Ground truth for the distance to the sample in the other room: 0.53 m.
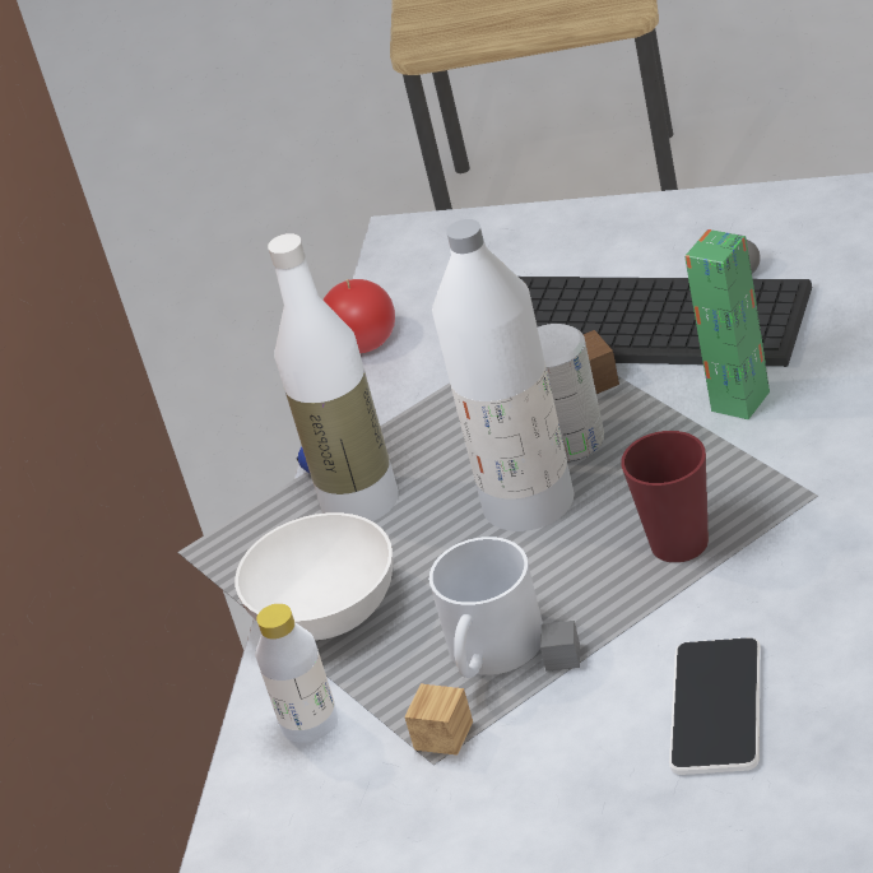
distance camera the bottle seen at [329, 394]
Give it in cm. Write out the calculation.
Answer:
True size ~ 7.4 cm
Opposite edges: (284, 390), (362, 367)
Size in pixels = sqrt((362 - 284)**2 + (390 - 367)**2) = 81 px
Focal length ~ 2480 px
Depth = focal length * true size / size in pixels = 2480 * 7.4 / 81 = 226.6 cm
